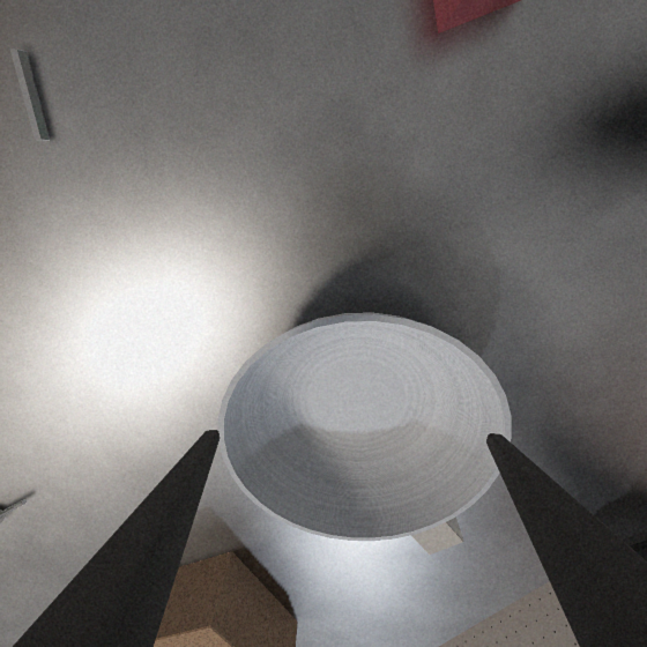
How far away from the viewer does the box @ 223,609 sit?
0.246 m.
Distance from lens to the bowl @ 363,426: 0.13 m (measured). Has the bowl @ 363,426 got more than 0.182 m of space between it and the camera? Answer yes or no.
No.
